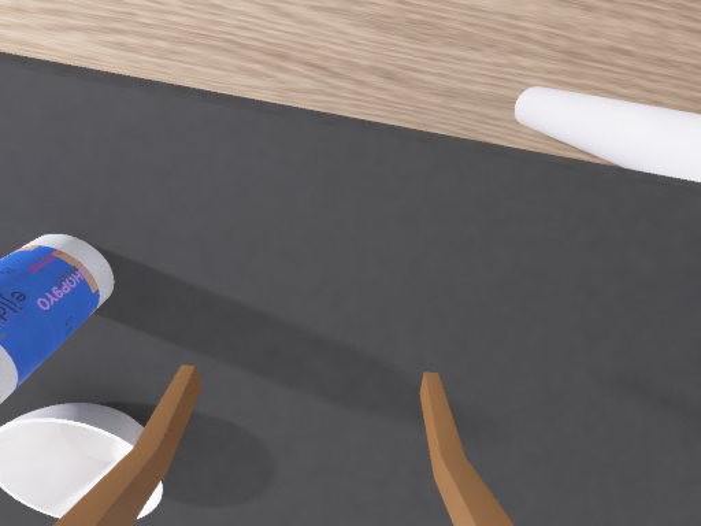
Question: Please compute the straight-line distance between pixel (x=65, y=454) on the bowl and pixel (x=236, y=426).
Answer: Approximately 134mm

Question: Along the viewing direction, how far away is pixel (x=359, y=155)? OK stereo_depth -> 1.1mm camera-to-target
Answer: 1.1mm can't be right. It looks like about 194mm.

